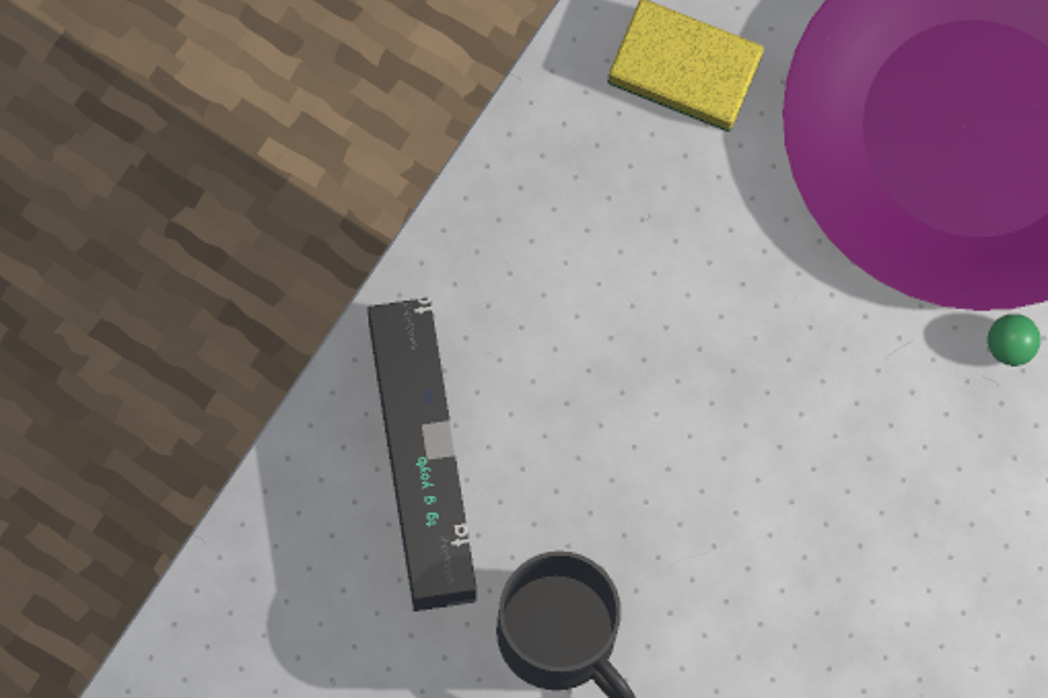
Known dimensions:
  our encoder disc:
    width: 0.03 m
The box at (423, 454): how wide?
Around 0.04 m.
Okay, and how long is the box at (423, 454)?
Around 0.2 m.
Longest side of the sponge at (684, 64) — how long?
Around 0.09 m.
